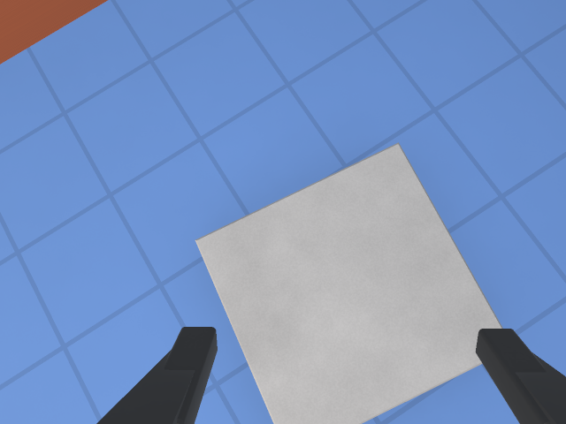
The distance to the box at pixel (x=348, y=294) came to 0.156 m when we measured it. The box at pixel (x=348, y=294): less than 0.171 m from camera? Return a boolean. true
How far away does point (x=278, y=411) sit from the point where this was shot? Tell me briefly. It's 0.151 m away.
